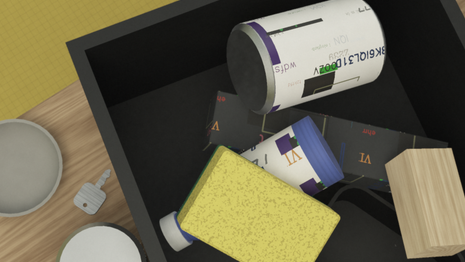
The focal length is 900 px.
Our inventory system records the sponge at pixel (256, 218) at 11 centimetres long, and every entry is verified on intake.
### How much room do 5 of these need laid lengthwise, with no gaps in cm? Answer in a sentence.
That would be 55 centimetres.

